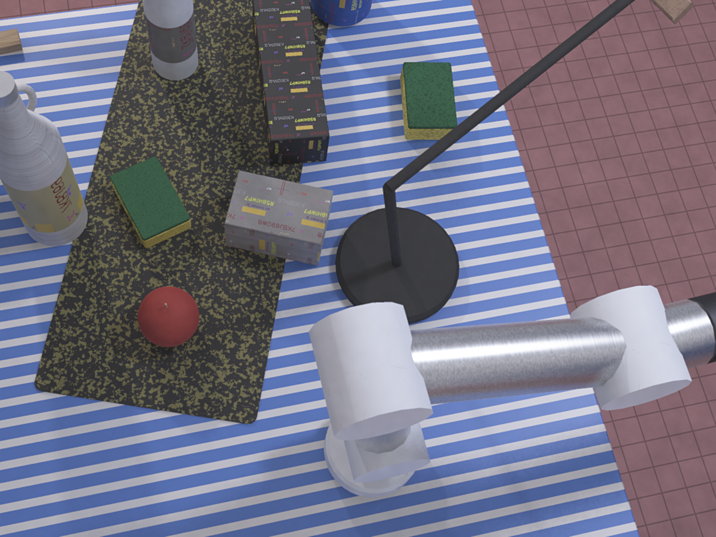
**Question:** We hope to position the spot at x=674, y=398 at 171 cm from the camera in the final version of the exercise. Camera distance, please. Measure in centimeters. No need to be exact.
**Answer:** 203

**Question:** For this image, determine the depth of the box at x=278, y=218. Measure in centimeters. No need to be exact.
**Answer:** 118

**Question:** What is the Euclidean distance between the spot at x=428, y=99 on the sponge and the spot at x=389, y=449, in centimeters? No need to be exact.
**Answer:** 51

